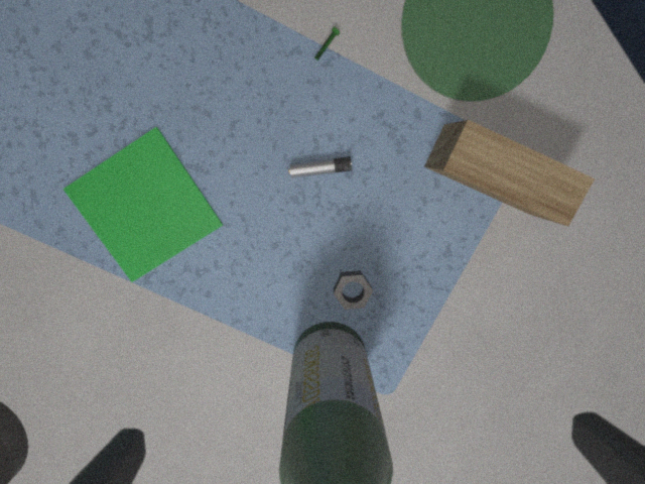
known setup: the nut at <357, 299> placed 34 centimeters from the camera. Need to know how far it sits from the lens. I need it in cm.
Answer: 34 centimeters
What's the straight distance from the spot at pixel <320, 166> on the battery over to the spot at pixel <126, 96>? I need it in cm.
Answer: 15 centimeters
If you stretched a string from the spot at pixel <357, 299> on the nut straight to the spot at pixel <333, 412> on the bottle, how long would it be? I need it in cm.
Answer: 12 centimeters
